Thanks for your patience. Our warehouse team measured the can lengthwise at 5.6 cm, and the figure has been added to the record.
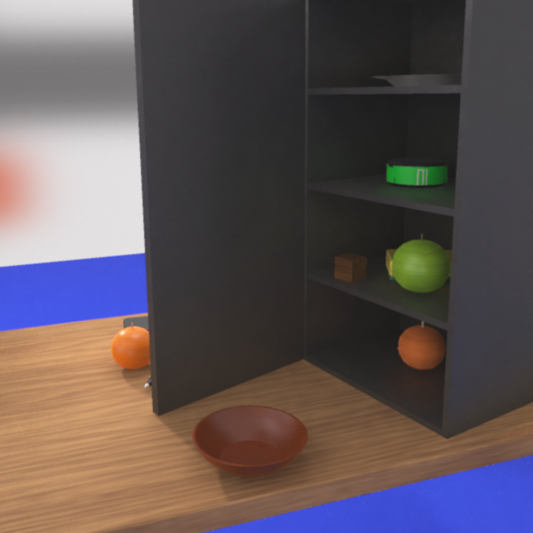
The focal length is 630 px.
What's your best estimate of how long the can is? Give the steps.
Actual size = 5.6 cm (given)
There's nothing to calculate: the length is 5.6 cm.
